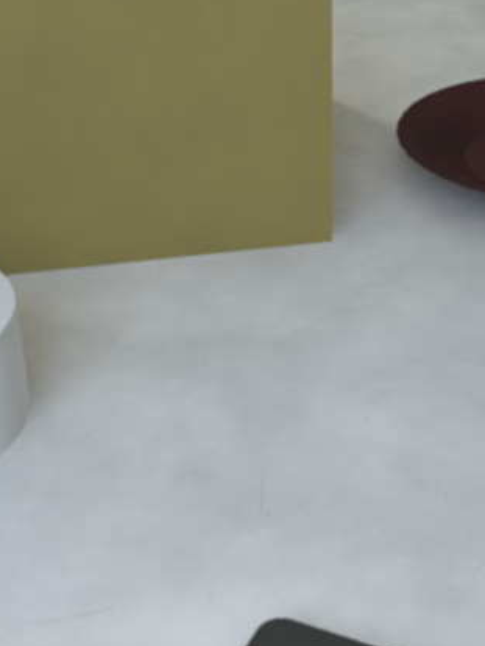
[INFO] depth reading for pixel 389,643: 41 centimetres
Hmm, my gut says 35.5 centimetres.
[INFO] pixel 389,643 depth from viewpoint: 41 centimetres
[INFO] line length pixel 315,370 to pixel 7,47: 19.1 centimetres
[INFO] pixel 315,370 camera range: 54.2 centimetres
